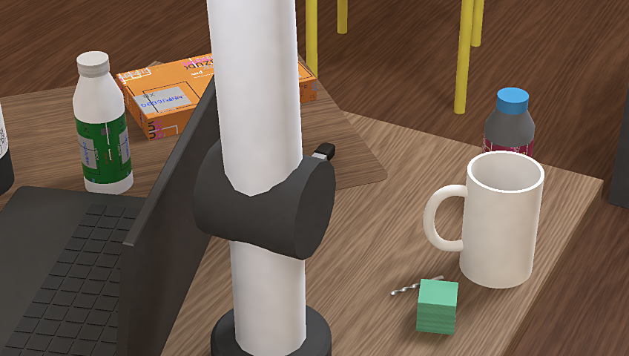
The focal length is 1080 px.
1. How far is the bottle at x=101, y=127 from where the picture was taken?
I'd say 41.3in.
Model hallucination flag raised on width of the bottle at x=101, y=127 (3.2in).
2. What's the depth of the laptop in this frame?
39.1in.
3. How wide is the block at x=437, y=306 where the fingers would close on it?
roughly 1.2in
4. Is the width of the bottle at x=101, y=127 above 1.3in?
yes
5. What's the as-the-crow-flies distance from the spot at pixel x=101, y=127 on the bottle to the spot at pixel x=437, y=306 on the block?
Straight line: 14.7in.
